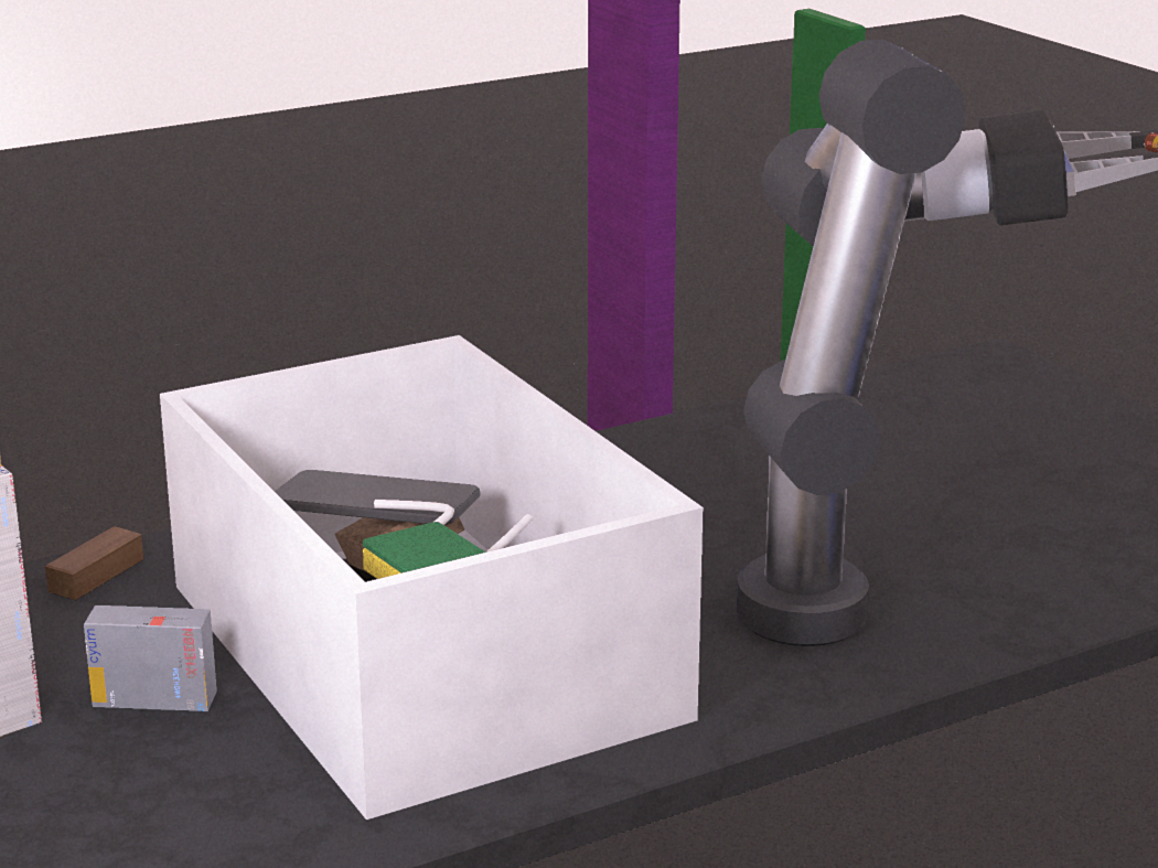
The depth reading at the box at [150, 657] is 1.52 m.
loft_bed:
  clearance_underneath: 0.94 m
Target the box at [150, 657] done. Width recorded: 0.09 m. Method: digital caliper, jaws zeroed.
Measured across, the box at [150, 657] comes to 0.09 m.
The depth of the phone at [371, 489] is 1.62 m.
